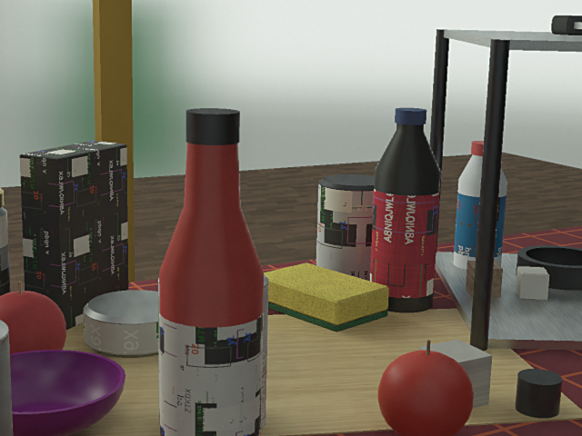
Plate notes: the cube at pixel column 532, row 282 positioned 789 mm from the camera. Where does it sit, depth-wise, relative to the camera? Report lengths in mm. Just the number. 789
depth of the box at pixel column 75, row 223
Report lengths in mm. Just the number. 707
